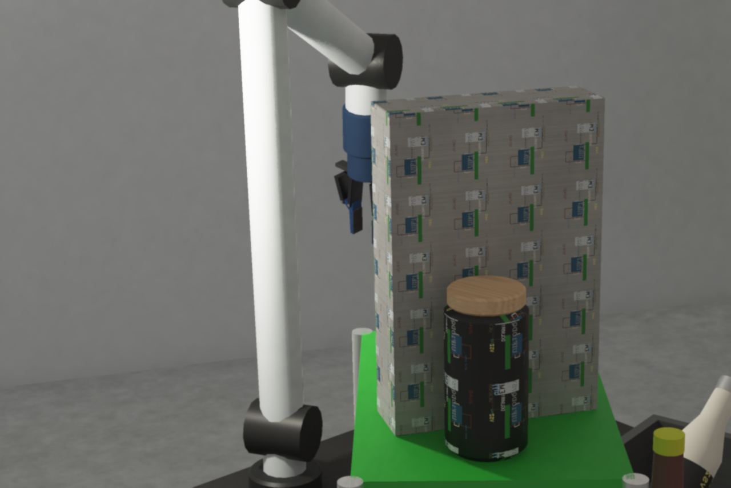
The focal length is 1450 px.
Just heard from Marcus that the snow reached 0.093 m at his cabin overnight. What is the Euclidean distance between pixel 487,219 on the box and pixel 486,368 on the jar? 0.133 m
